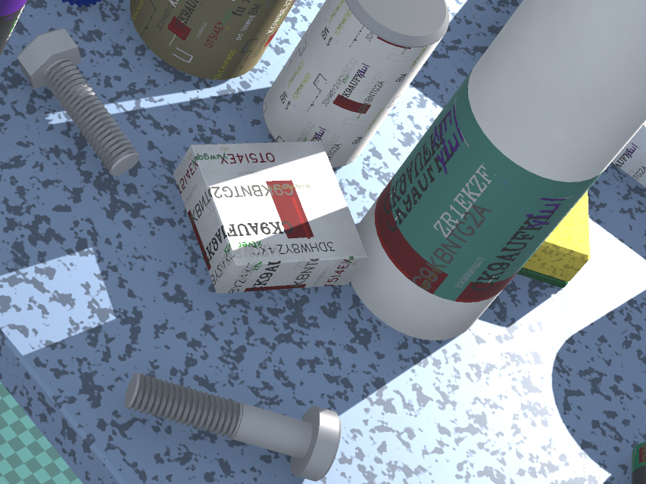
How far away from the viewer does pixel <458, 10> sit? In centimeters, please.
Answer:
Approximately 141.6 cm
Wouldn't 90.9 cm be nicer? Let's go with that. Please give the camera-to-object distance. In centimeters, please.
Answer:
Approximately 141.6 cm
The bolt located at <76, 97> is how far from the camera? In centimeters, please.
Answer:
Approximately 120.4 cm
